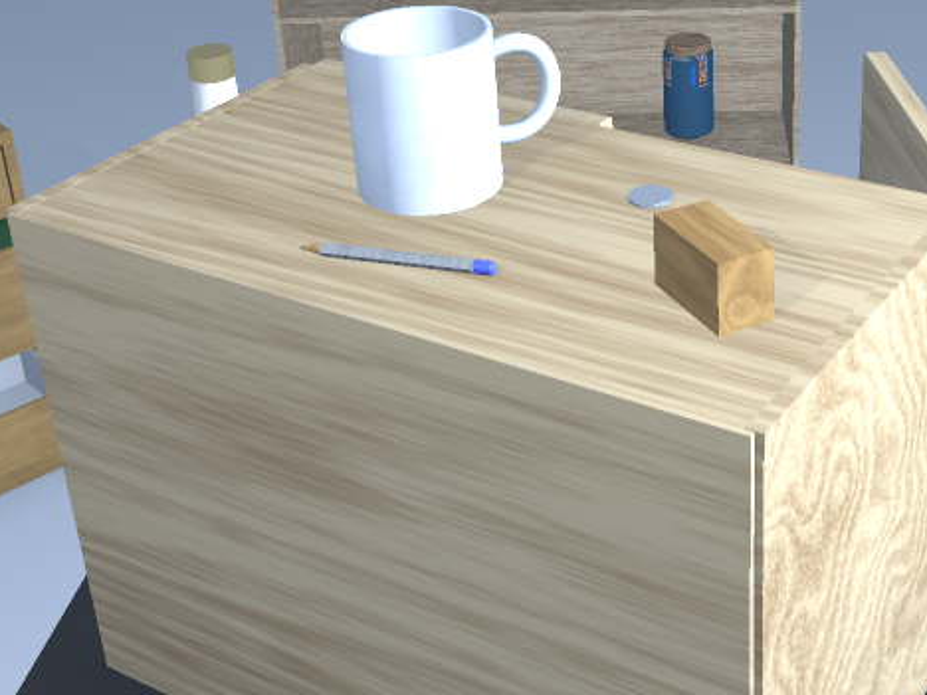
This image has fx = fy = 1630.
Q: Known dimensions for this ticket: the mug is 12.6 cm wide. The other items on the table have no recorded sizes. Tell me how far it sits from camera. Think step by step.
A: Physical span ≈ 12.6 cm (as stated)
Endpoints: (351, 118), (558, 94)
Apparent span = sqrt((558 - 351)^2 + (118 - 94)^2) = 208 px
Distance from the camera = focal length * physical span / apparent span = 1630 * 12.6 / 208 = 98.7 cm
